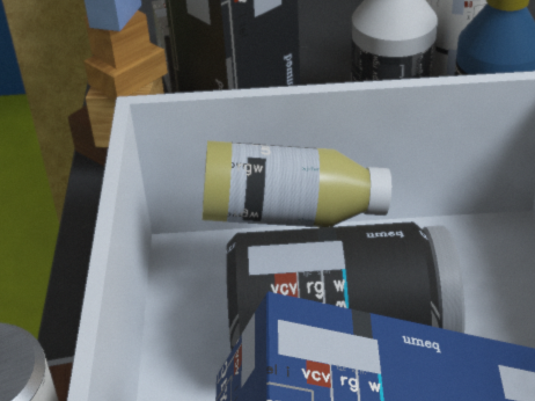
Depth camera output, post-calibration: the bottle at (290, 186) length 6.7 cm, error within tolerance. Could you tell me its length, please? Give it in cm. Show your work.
Actual size = 6.7 cm (from the question)
There's nothing to calculate: the length is 6.7 cm.
